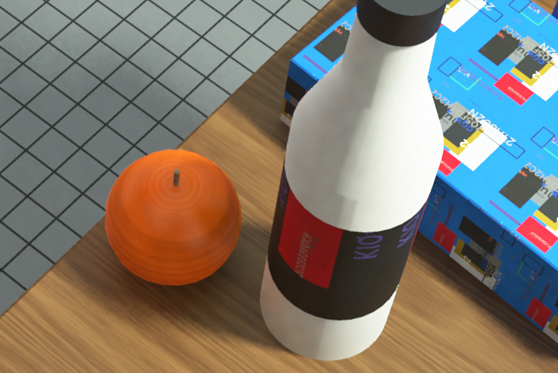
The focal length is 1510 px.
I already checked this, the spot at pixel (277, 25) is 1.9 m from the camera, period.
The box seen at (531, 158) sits 0.838 m from the camera.
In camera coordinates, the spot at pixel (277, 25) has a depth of 1.9 m.
